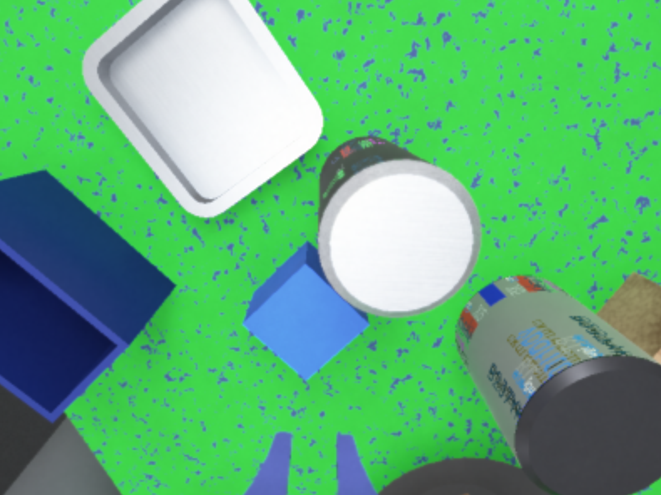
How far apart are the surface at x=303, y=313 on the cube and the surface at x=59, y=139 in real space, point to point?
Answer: 16.8 centimetres
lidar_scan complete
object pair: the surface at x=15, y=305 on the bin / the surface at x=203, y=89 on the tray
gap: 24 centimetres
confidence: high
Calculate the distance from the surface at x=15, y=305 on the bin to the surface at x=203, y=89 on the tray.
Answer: 24 centimetres
